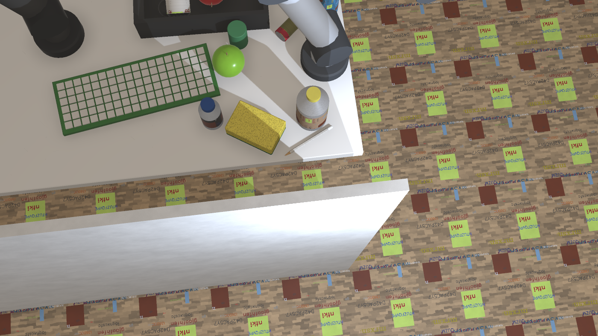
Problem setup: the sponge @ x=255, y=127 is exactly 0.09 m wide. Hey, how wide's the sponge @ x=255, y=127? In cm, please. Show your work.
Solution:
True span ~ 9.0 cm (given)
So the width is 9.0 cm.
